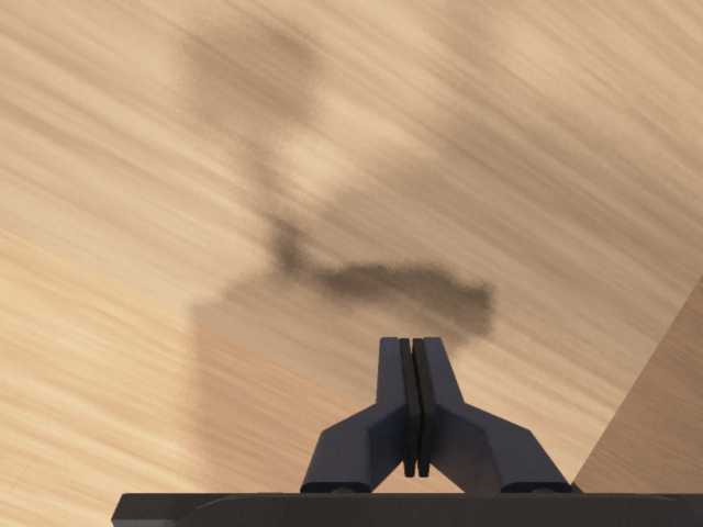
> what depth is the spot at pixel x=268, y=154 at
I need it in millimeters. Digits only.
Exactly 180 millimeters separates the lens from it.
180
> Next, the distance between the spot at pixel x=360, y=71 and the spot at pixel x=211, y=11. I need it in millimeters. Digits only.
56
